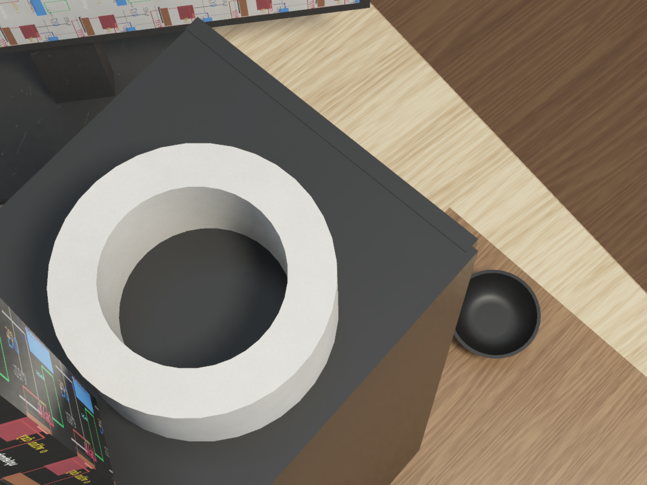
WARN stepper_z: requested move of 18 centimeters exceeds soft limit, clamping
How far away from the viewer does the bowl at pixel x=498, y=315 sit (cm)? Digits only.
102.2
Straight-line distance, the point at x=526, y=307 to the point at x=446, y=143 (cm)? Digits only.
17.3
